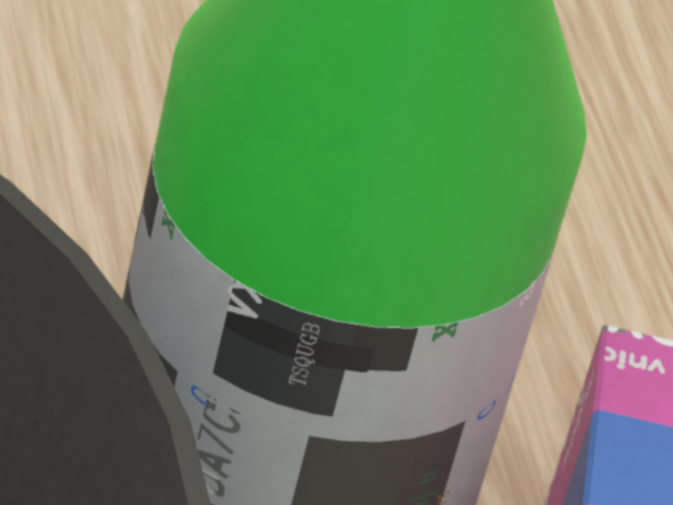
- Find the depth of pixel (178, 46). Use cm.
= 51
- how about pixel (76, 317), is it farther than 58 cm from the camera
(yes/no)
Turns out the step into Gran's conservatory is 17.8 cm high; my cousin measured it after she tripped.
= no
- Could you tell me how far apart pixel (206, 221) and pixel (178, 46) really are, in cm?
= 2.7
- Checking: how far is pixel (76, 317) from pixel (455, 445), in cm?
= 6.7
